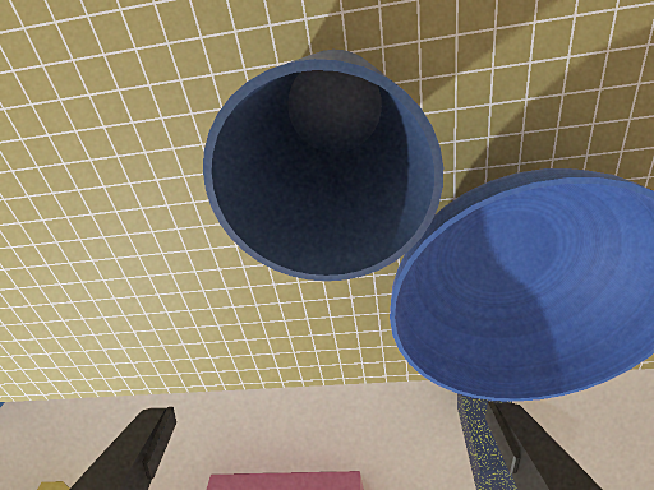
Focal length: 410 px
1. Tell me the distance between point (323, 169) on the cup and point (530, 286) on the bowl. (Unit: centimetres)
About 17.2 cm, straight-line.
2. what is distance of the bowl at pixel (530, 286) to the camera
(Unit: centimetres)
The bowl at pixel (530, 286) sits about 28.4 cm away.
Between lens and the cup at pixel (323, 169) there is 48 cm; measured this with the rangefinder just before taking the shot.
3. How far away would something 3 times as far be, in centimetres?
It works out to 144 cm.
